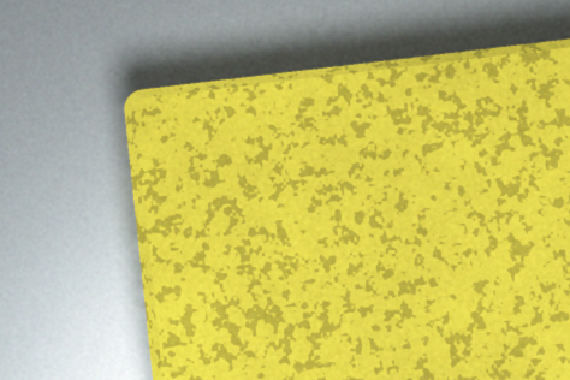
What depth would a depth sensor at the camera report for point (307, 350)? Roughly 18.3 cm.
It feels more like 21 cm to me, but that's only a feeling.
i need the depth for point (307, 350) Maybe 18.3 cm.
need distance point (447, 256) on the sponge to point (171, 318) Close to 5 cm.
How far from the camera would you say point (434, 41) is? It's about 22.6 cm away.
